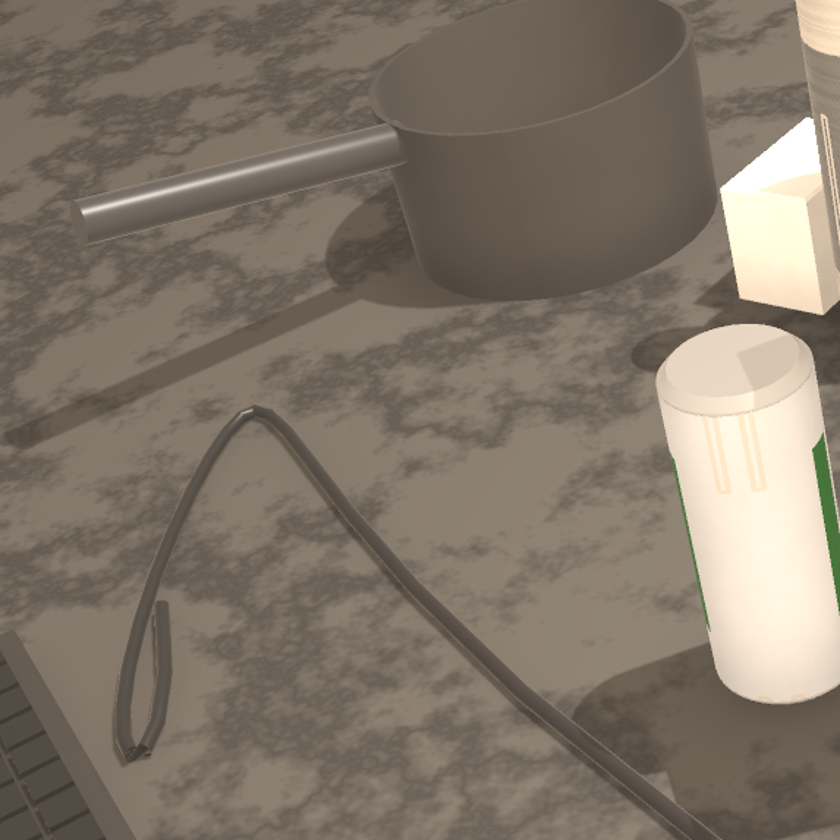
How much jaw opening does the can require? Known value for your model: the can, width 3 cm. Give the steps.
Actual size = 3.0 cm, as given
Answer: 3.0 cm
